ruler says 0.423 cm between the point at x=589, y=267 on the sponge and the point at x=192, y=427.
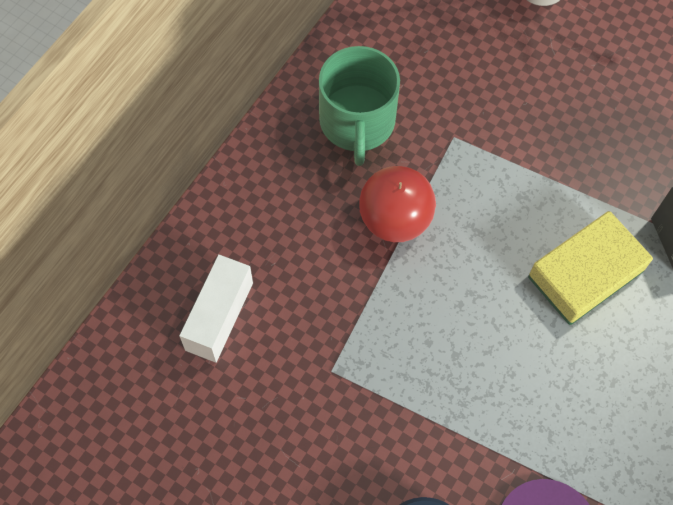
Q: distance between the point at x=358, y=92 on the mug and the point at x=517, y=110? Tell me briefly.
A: Roughly 0.177 m in a straight line.
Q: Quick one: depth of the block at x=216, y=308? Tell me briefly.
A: The depth is 1.006 m.
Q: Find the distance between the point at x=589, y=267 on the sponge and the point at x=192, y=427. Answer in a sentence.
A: About 0.423 m, going by the photo. Is 0.423 cm a typo?
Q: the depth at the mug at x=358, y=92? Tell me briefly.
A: It's roughly 1.154 m from the lens.
